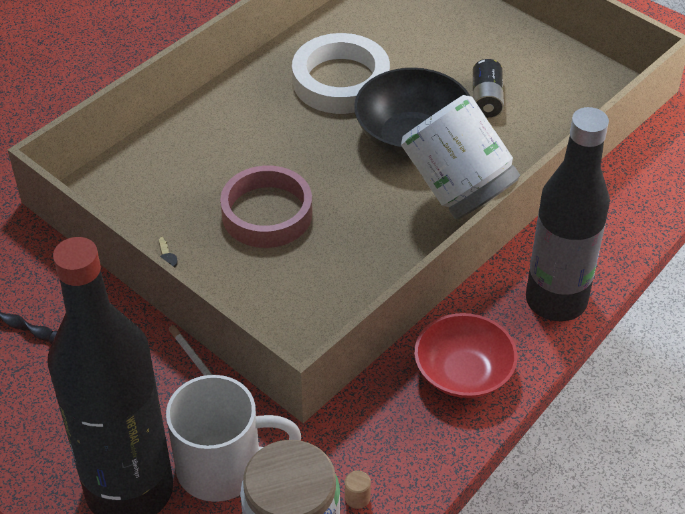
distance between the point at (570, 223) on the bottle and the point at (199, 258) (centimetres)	37.3
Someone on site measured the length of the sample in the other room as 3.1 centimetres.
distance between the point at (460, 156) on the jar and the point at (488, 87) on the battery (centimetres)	19.7
